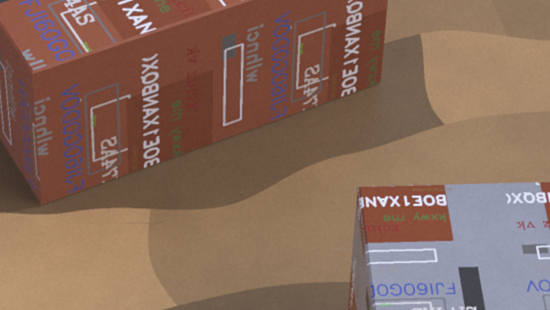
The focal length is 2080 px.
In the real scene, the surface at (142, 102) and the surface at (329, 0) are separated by 3 inches, point to point.
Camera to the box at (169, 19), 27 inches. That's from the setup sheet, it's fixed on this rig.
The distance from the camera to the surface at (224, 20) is 27 inches.
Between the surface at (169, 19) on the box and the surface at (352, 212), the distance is 4 inches.
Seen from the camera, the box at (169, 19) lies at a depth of 27 inches.
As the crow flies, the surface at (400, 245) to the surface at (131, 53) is 5 inches.
